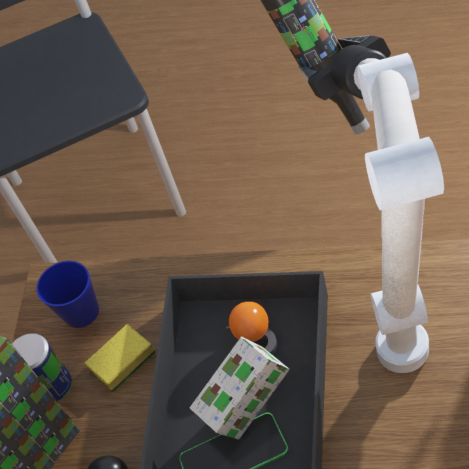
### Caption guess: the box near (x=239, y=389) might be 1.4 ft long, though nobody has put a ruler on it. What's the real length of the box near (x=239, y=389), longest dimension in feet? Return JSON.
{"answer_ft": 0.5}

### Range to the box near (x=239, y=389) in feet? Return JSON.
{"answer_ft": 4.7}

